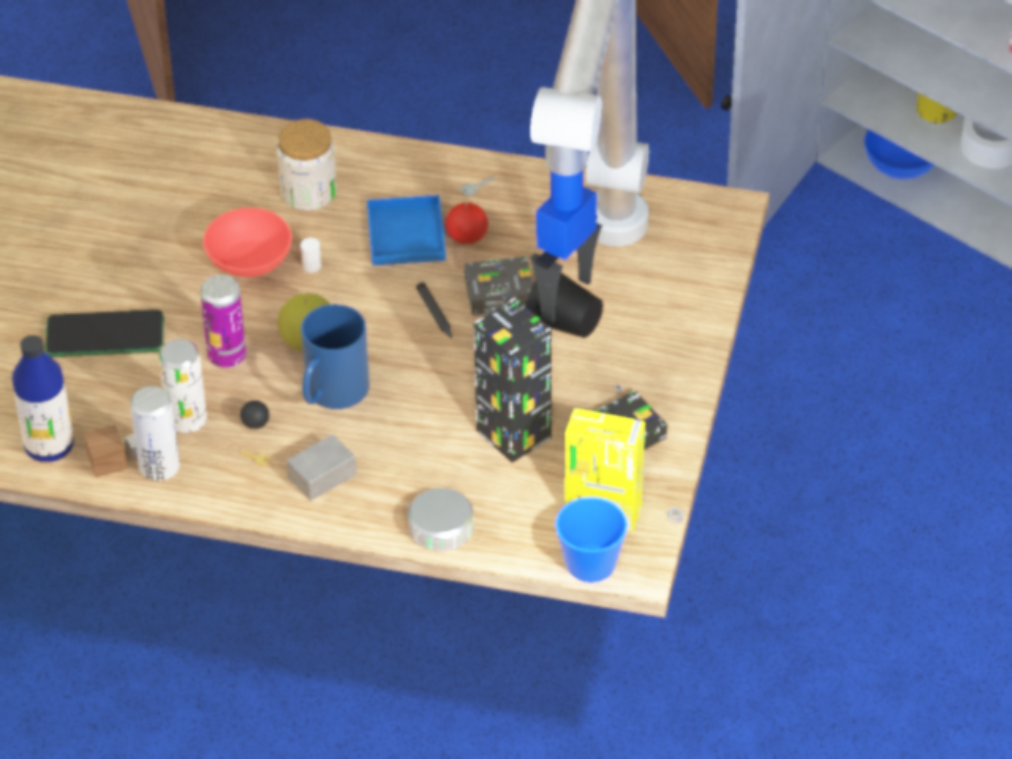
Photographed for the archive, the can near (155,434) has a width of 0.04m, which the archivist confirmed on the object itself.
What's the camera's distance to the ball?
3.36m

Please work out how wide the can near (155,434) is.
0.04m

